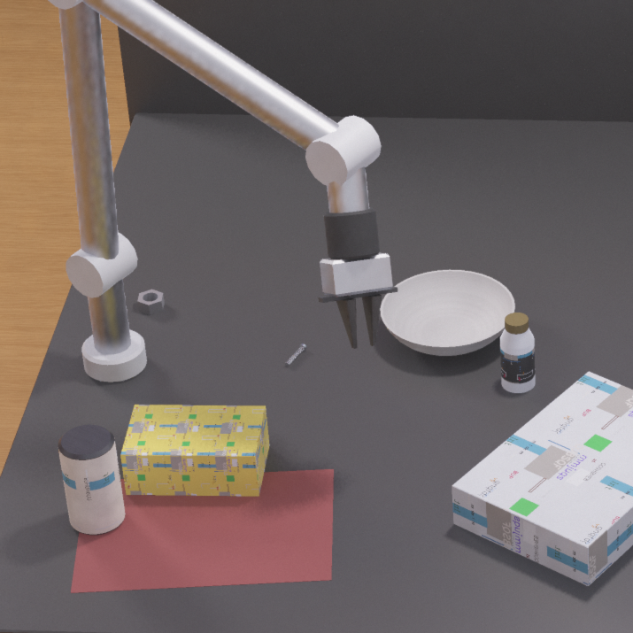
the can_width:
0.06 m
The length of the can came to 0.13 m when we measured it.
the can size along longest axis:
0.13 m
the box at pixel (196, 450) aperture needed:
0.11 m
